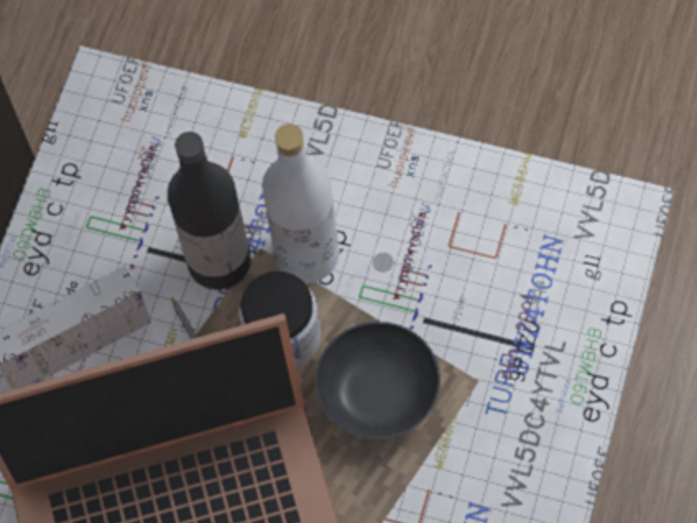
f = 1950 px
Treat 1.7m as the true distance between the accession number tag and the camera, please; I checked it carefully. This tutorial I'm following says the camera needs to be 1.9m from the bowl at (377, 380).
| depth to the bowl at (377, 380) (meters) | 2.2 |
